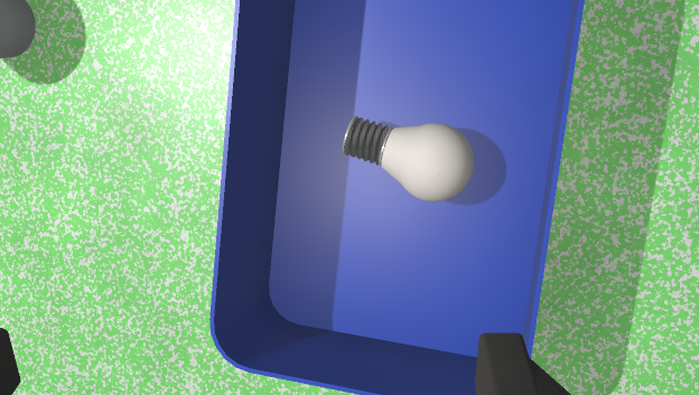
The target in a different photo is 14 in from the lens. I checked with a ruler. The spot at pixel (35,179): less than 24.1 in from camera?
Yes
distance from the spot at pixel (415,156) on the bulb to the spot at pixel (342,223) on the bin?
3.4 in
